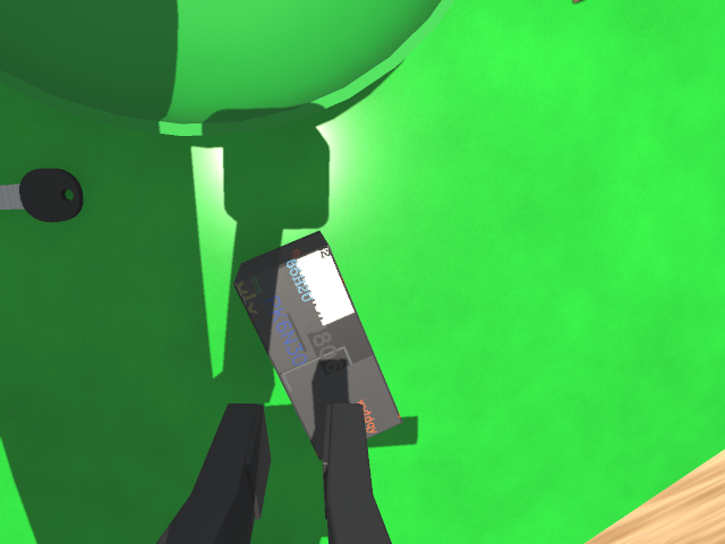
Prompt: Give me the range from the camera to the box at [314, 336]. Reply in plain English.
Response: The camera is 154 mm from the box at [314, 336].

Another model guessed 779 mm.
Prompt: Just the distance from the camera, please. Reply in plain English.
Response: It's about 154 mm away.

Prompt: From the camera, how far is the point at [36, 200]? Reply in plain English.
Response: About 159 mm.

